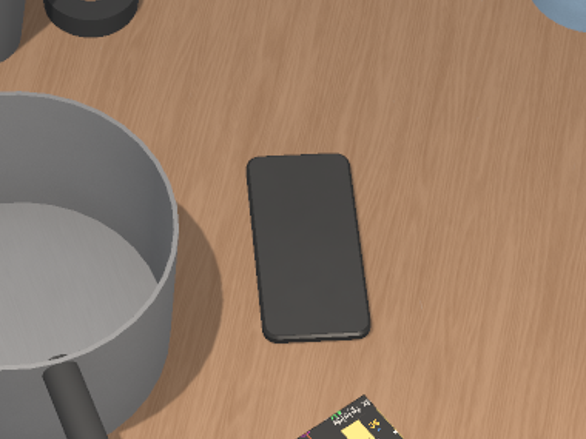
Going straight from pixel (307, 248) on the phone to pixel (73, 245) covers 0.15 meters.
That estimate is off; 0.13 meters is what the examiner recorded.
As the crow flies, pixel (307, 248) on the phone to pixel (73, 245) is 0.13 meters.
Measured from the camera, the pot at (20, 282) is 1.25 meters away.
